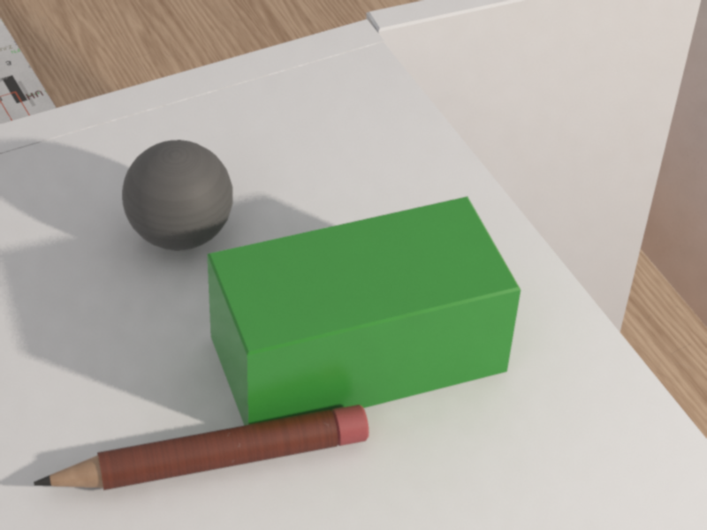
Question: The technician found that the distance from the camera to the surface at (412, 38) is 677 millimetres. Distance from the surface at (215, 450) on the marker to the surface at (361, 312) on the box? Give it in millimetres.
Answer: 64

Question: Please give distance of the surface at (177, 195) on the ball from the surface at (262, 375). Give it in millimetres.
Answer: 84

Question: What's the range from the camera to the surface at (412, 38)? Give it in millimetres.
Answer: 677

